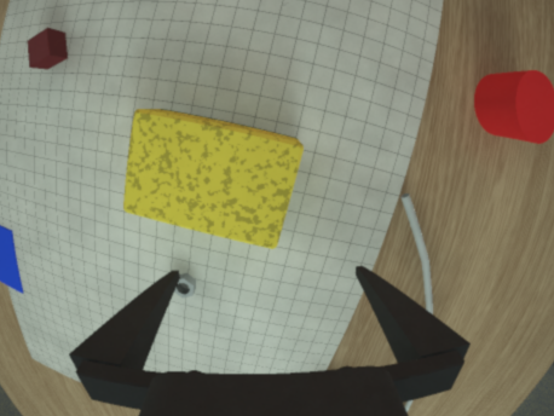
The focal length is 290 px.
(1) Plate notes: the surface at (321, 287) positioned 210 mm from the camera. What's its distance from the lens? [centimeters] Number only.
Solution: 21
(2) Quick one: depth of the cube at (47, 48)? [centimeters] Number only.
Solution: 13.4
